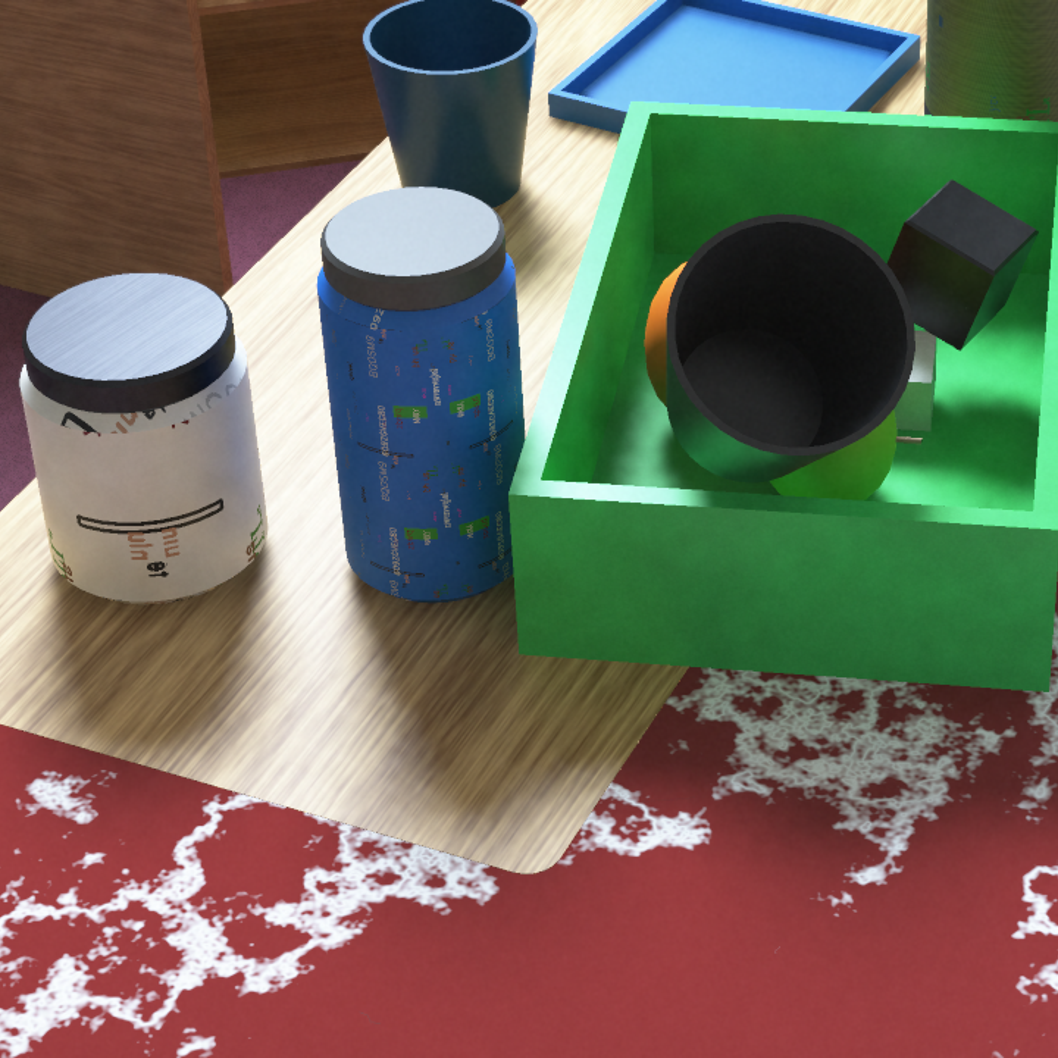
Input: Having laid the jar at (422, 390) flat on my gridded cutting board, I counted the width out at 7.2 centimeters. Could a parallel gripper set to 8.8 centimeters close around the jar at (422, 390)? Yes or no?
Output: yes
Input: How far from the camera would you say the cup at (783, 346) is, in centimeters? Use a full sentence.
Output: The z-distance from the camera to the cup at (783, 346) is 115.6 centimeters.
